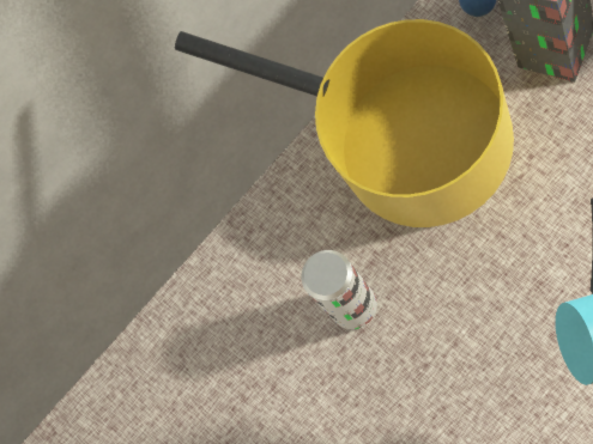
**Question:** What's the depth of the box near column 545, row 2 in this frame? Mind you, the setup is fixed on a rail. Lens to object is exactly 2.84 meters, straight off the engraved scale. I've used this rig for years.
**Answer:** It's 2.84 meters away.

